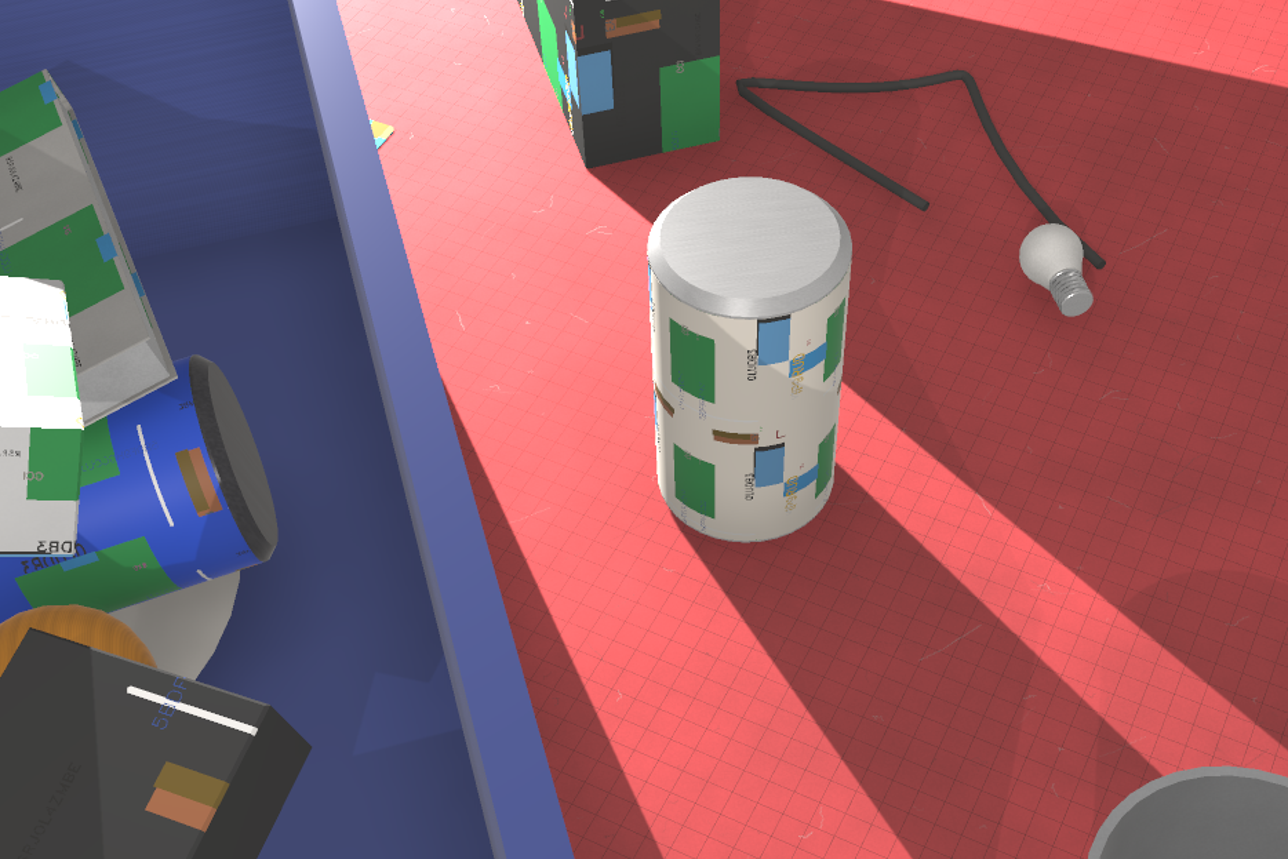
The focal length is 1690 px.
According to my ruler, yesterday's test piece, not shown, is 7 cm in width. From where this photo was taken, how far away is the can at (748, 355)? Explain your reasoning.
Physical span ~ 6.3 cm
Edge pixels: (652, 359), (843, 359)
Span in the image = 843 - 652 = 191 px
Distance from the camera = focal length * physical span / span in the image = 1690 * 6.3 / 191 = 55.7 cm
